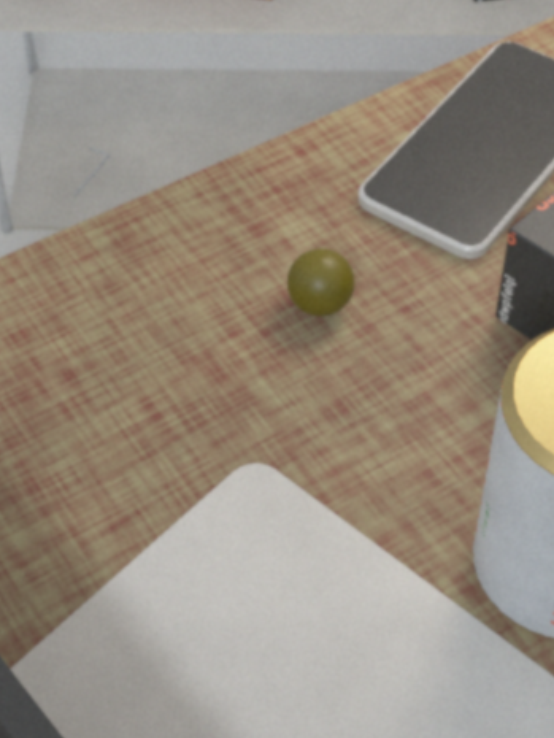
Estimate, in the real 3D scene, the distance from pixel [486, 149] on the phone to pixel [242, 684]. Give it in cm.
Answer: 30.9cm
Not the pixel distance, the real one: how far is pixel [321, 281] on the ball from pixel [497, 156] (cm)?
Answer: 13.5cm
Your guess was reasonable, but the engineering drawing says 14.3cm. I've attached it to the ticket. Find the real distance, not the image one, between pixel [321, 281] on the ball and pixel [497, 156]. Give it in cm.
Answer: 14.3cm
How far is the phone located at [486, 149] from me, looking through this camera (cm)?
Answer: 79.3cm
